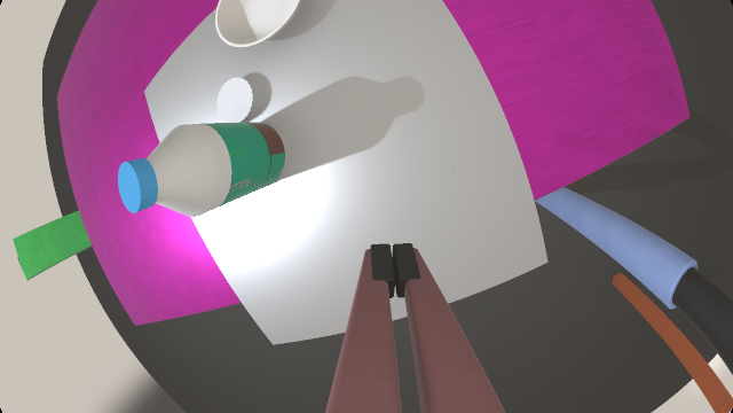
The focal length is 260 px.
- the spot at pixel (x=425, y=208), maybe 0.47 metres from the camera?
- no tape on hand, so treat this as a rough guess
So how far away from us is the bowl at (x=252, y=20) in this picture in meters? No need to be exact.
0.21

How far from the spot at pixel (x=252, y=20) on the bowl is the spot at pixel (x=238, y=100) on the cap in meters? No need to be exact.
0.09

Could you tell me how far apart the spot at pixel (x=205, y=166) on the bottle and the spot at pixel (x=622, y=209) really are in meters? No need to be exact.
1.43

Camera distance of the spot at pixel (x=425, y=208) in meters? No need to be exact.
0.24

